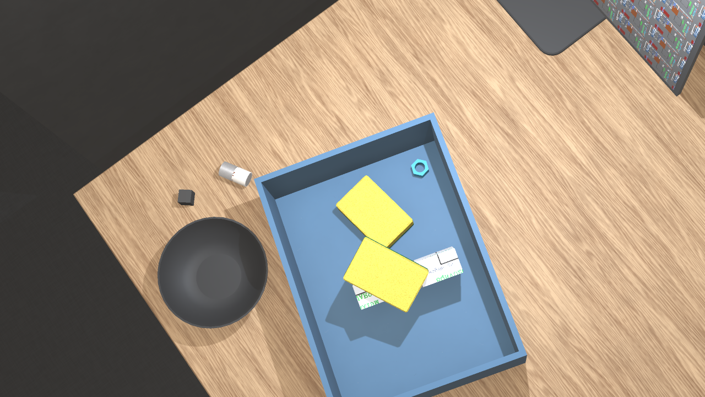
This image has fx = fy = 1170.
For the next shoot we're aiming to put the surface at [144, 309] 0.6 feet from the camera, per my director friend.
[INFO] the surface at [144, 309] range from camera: 9.5 feet
